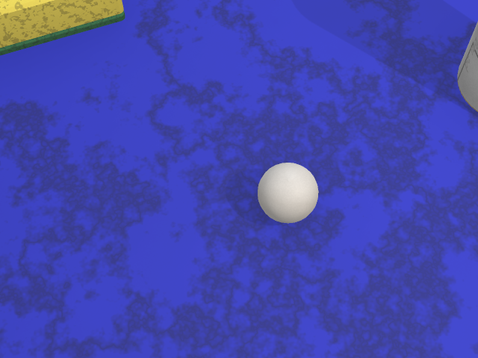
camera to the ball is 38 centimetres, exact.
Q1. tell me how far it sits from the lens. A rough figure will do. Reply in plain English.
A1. Seen from the camera, the ball lies at a depth of 38 centimetres.

